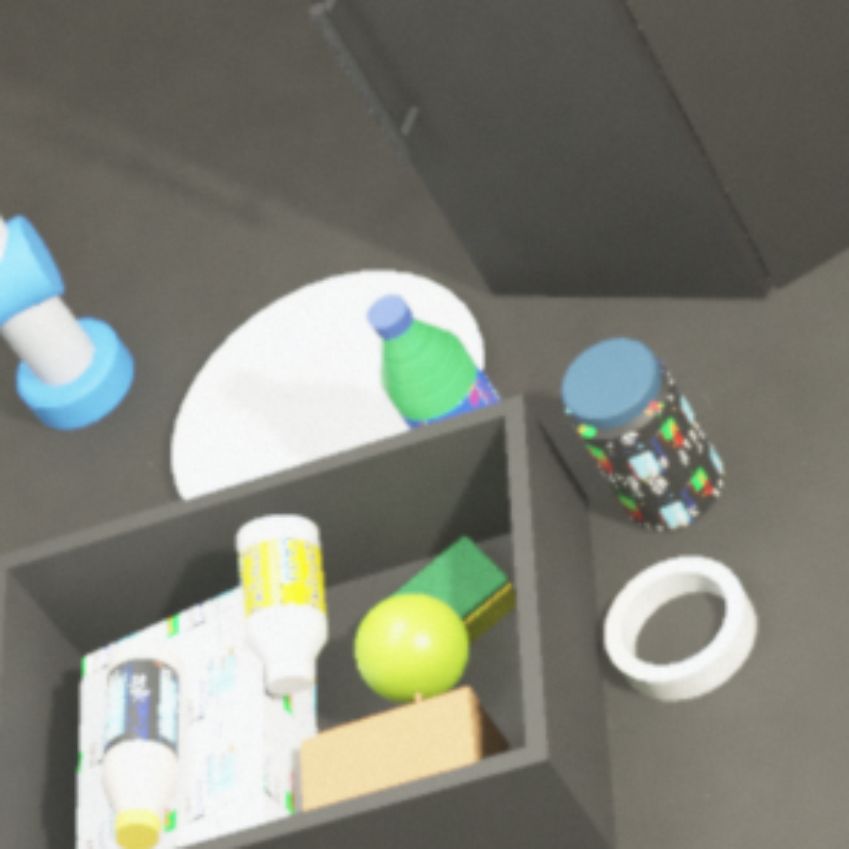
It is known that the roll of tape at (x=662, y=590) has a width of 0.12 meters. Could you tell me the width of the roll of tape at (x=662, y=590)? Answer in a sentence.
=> Edge to edge, the roll of tape at (x=662, y=590) spans 0.12 meters.
